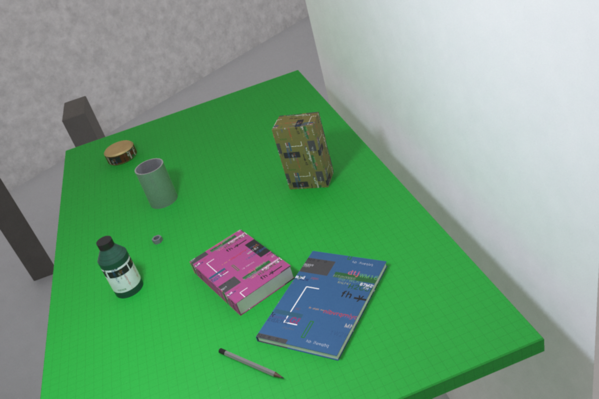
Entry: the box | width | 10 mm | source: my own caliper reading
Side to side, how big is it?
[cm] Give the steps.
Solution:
10 mm can't be right, so I'll go by the picture.
Distance from the camera ~ 130.0 cm
Endpoints: (280, 157), (327, 145)
Span in the image = sqrt((327 - 280)**2 + (157 - 145)**2) = 49 px
Focal length ~ 600 px
Real span = distance from the camera * span in the image / focal length = 130.0 * 49 / 600 = 10.6 cm
